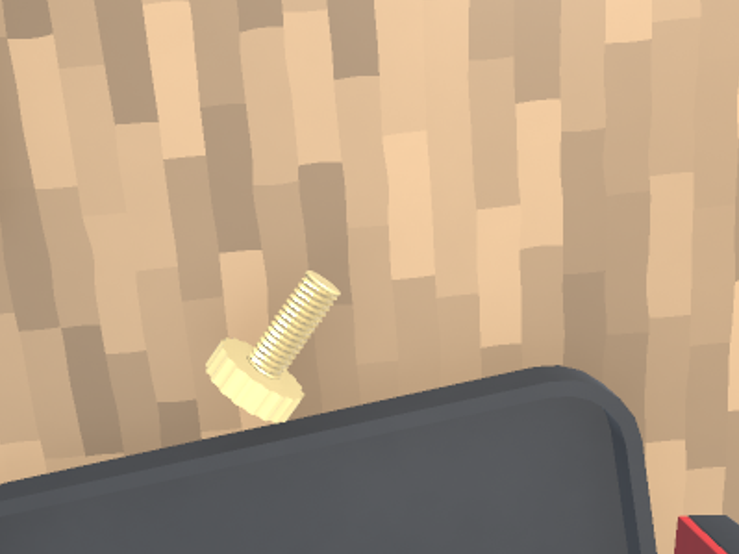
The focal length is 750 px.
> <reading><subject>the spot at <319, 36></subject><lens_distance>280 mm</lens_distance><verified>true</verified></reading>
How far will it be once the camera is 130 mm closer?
150 mm
